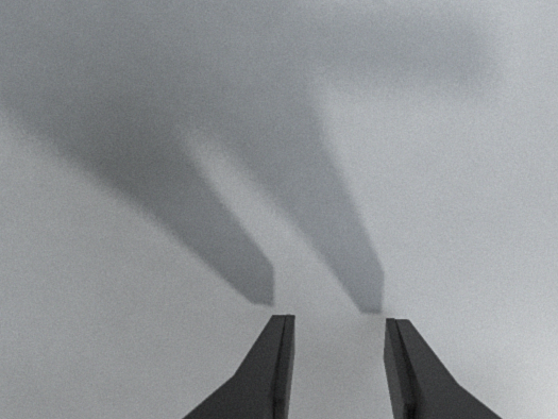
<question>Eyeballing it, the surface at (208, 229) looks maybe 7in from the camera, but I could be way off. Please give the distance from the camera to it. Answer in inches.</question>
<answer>The camera is 4.2in from the surface at (208, 229).</answer>
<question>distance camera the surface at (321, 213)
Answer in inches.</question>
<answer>Close to 4in.</answer>
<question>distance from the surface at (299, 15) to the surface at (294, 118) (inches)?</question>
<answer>Around 0.7in, point to point.</answer>
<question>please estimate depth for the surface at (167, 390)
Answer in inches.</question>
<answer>About 4.7in.</answer>
